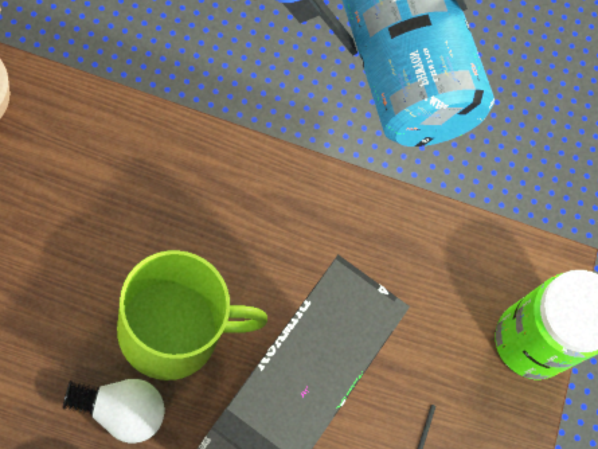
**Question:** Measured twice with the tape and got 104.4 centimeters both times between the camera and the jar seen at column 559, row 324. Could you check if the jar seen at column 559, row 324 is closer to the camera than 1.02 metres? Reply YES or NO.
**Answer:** NO

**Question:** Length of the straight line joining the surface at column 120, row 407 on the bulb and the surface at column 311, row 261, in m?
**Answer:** 0.239

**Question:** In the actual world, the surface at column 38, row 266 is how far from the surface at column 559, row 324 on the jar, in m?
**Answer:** 0.47

